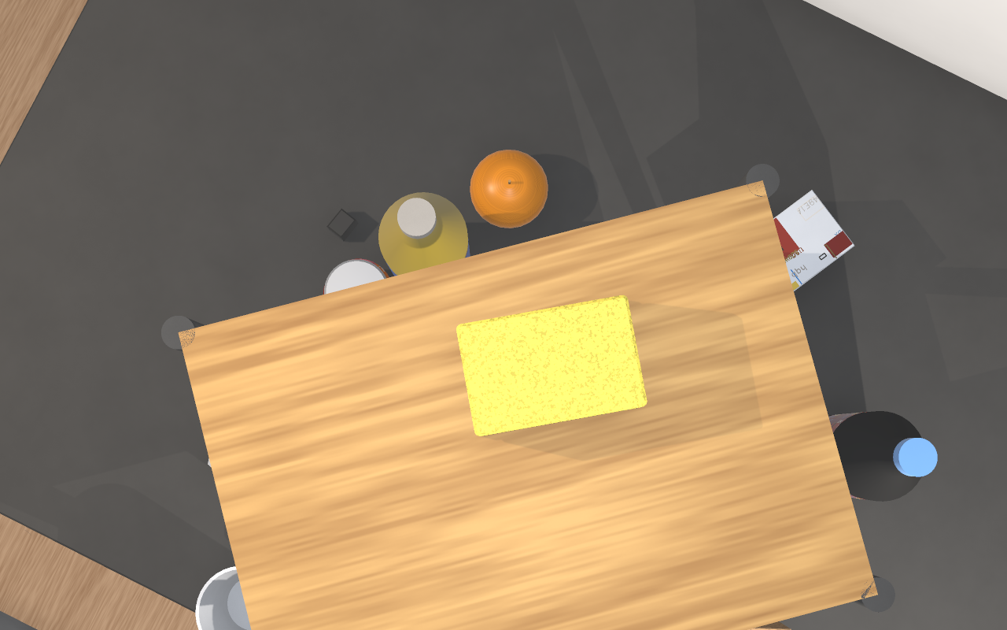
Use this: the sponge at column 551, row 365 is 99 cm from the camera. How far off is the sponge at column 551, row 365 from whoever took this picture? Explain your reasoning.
Depth: about 99.0 cm (given)
No estimate is needed, so the answer is 99.0 cm.
